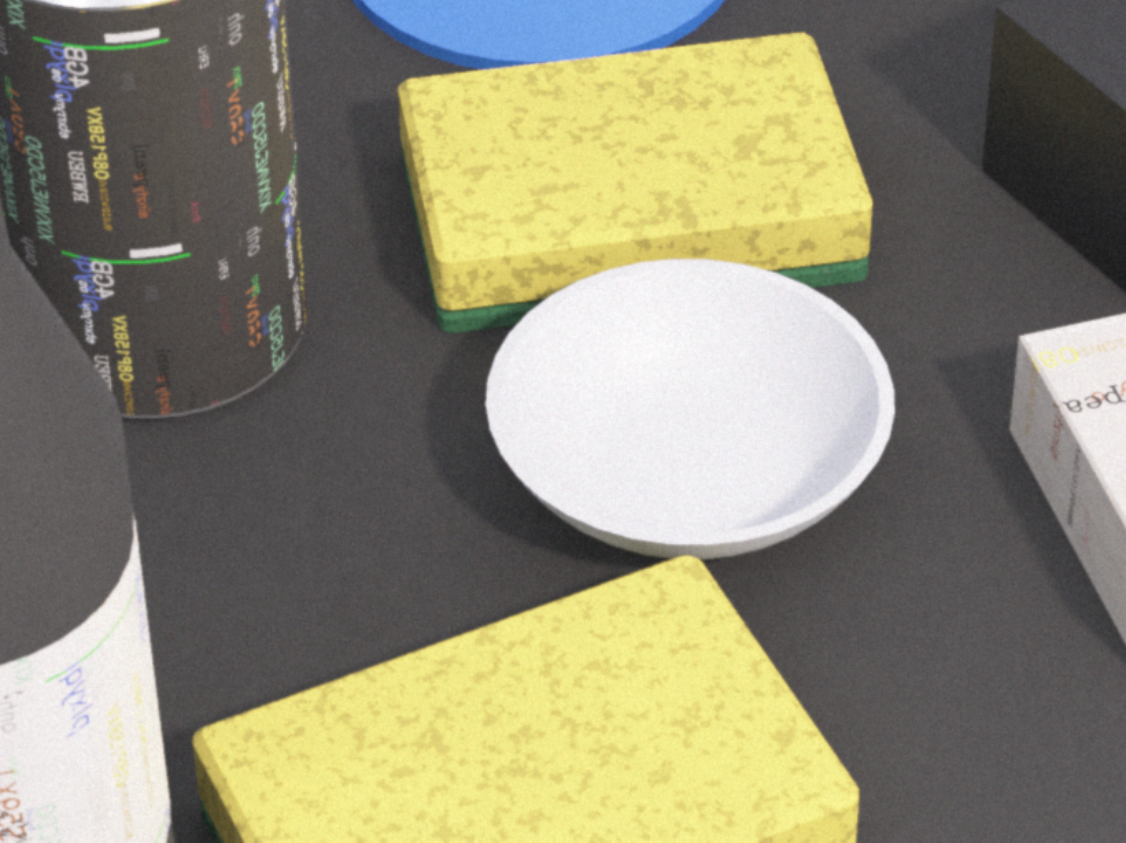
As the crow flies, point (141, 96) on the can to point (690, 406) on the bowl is 144 millimeters.
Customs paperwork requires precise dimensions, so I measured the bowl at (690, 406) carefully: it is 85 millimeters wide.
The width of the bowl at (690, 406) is 85 millimeters.
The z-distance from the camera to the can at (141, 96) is 755 millimeters.
